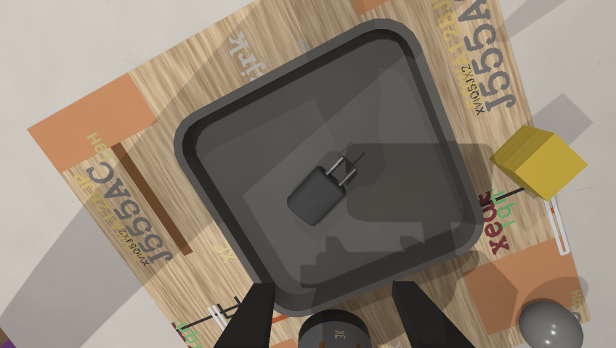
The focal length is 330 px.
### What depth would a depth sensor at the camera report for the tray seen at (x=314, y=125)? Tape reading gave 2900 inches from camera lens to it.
2900 inches can't be right. It looks like about 9.6 inches.

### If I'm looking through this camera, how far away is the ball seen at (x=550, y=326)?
10.1 inches

